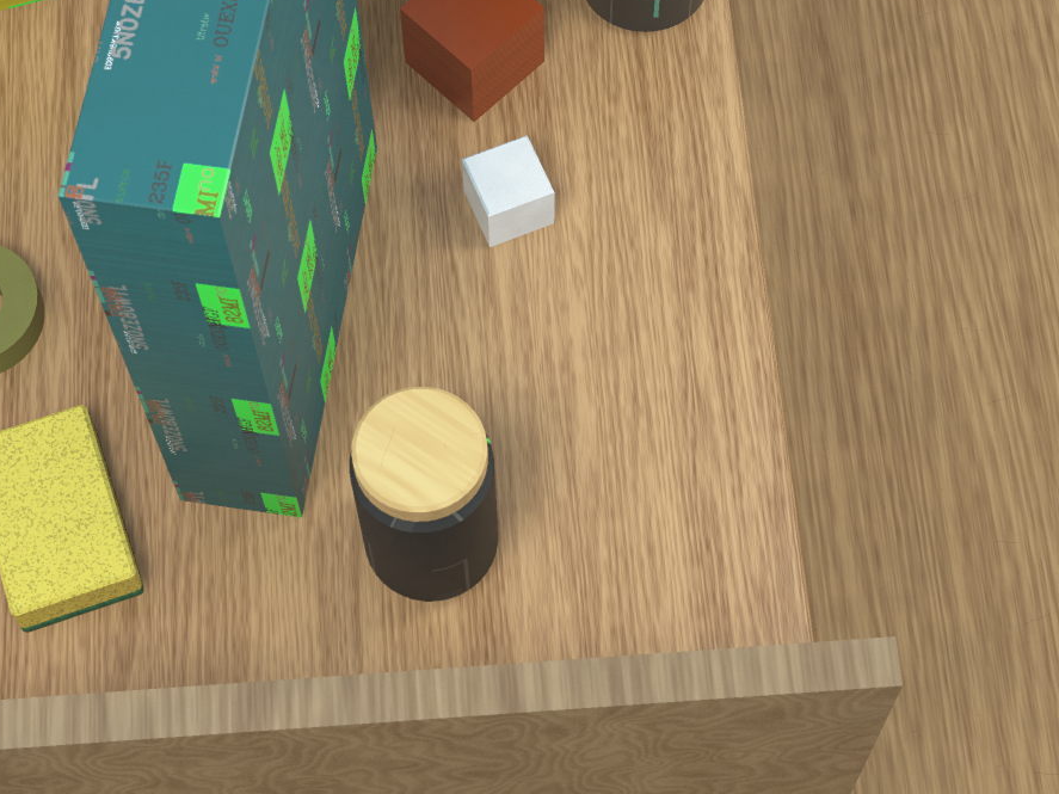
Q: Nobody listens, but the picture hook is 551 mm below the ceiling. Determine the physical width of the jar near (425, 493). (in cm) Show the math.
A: Distance from the camera ~ 100.6 cm
Opposite edges: (356, 505), (495, 482)
Size in the image = sqrt((495 - 356)**2 + (505 - 482)**2) = 141 px
Focal length ~ 2330 px
Physical size = distance from the camera * size in the image / focal length = 100.6 * 141 / 2330 = 6.1 cm
